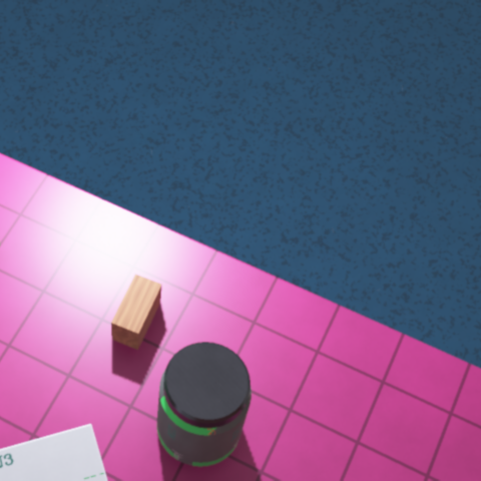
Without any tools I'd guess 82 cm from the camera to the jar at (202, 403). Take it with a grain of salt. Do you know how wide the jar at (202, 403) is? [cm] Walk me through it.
Depth: about 69.8 cm
Edges: (158, 400), (249, 407)
Apparent size = sqrt((249 - 158)^2 + (407 - 400)^2) = 91 px
Focal length: about 970 px
True size = depth * apparent size / focal length = 69.8 * 91 / 970 = 6.5 cm
